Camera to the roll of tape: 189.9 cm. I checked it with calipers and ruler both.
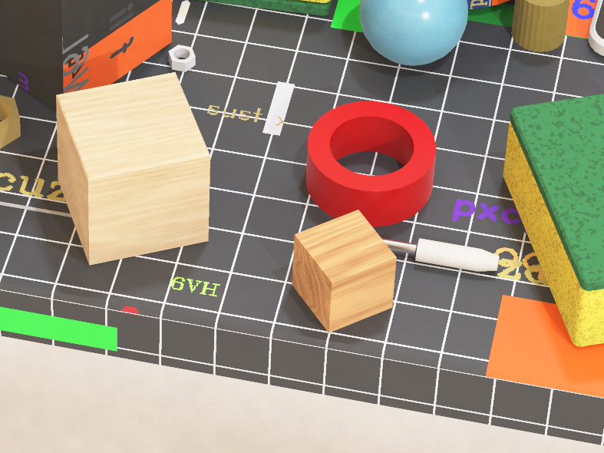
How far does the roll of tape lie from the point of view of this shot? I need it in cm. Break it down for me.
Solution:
Depth = 189.9 cm (as stated)
Answer: 189.9 cm
